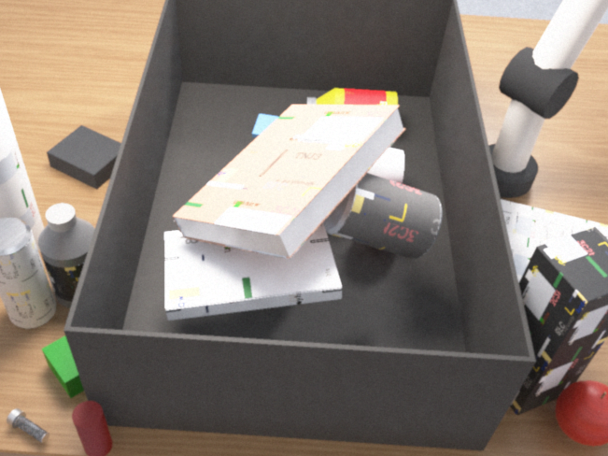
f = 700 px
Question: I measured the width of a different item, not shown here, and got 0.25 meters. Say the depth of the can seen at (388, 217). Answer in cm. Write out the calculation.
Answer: True span: about 7.2 cm
Opposite edges: (374, 246), (396, 182)
Apparent span = sqrt((396 - 374)^2 + (246 - 182)^2) = 68 px
Distance from the camera = focal length * true span / apparent span = 700 * 7.2 / 68 = 74.1 cm
